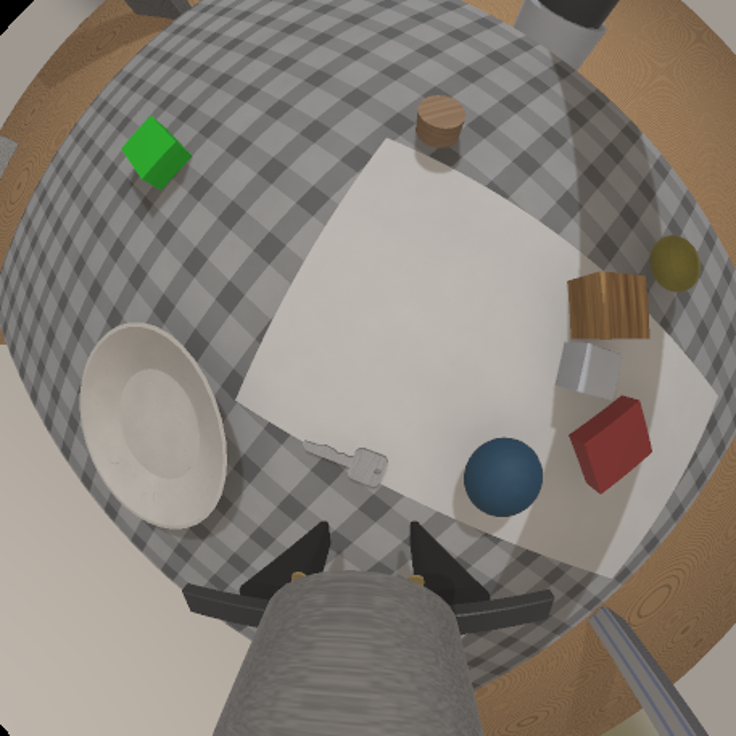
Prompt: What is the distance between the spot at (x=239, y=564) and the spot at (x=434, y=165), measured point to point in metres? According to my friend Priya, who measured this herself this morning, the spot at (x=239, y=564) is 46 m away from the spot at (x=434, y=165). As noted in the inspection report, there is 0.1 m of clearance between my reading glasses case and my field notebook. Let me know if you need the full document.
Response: 46 m can't be right. It looks like about 0.33 m.

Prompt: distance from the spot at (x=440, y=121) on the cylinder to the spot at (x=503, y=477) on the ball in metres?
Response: 0.209 m

